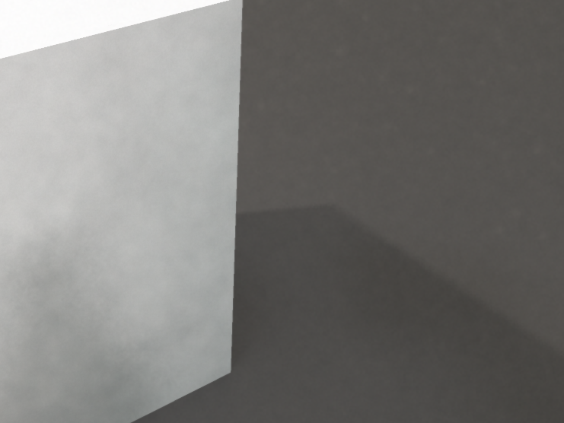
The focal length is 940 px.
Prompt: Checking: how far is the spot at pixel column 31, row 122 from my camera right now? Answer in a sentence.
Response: Measured from the camera, the spot at pixel column 31, row 122 is 515 millimetres away.

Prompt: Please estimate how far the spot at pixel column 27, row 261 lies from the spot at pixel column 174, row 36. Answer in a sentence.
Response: As the crow flies, the spot at pixel column 27, row 261 to the spot at pixel column 174, row 36 is 161 millimetres.

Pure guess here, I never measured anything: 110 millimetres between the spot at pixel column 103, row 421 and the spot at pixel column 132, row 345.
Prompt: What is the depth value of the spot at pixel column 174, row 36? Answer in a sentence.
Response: The distance between the lens and the spot at pixel column 174, row 36 is 555 millimetres.

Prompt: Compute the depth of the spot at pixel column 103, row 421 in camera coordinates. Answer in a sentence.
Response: The range from the camera to the spot at pixel column 103, row 421 is 669 millimetres.

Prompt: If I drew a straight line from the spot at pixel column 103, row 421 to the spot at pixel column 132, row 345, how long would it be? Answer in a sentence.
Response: Going straight from the spot at pixel column 103, row 421 to the spot at pixel column 132, row 345 covers 66 millimetres.

